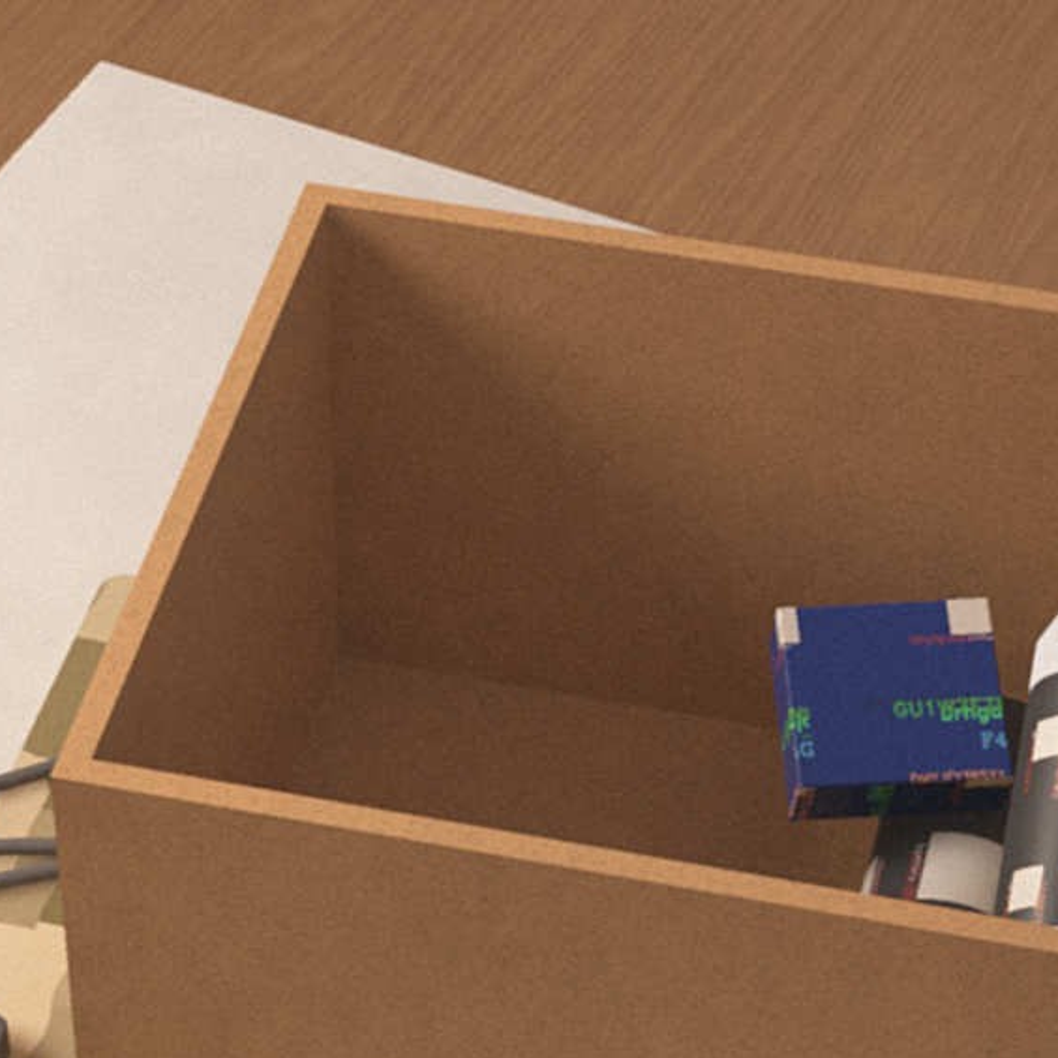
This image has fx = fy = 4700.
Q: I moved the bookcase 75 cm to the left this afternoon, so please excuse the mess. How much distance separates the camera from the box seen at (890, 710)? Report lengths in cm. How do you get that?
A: Actual span ≈ 7.7 cm
Edge pixels: (779, 715), (1001, 703)
Span in the image = √((1001 − 779)² + (715 − 703)²) = 222 px
Distance from the camera = focal length × actual span ÷ span in the image = 4700 × 7.7 ÷ 222 = 163.0 cm
